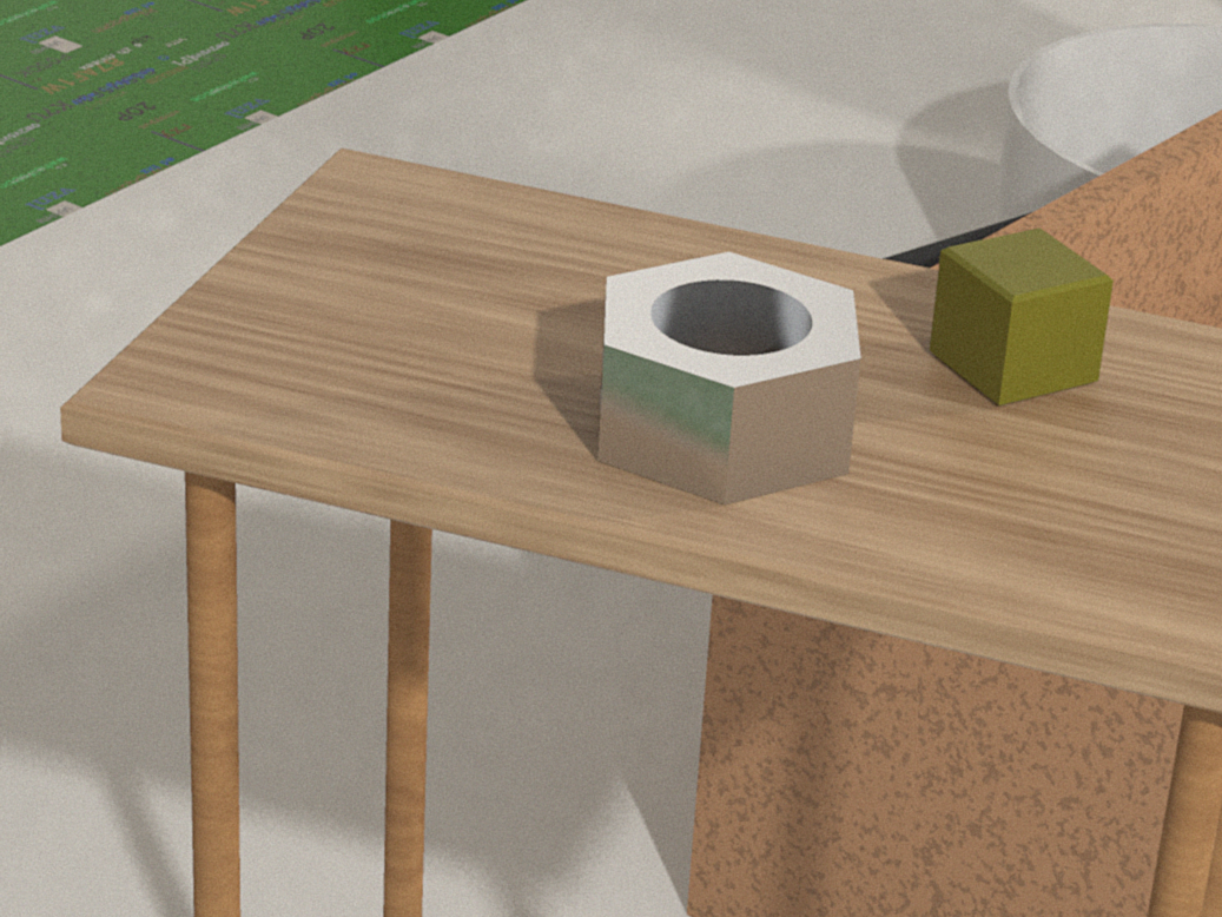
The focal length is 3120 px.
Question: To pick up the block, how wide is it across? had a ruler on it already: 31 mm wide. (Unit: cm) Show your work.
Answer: True span ~ 3.1 cm (from the question)
So the width is 3.1 cm.
